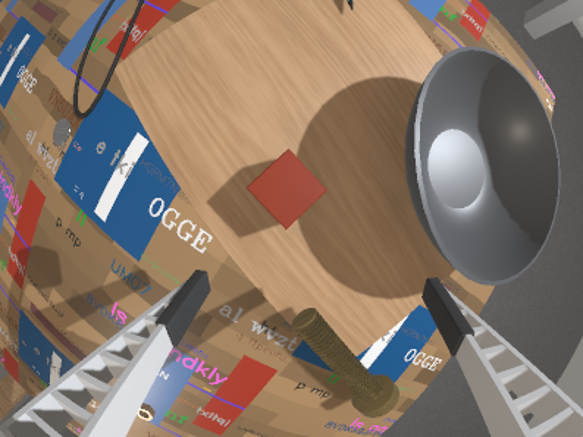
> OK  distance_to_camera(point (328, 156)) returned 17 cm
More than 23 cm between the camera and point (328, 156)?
no
